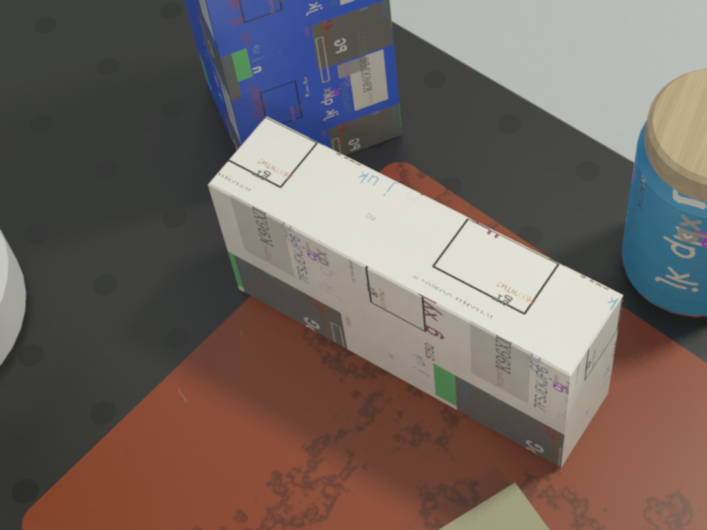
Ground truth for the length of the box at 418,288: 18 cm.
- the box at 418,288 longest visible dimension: 18 cm.
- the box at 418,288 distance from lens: 52.2 cm.
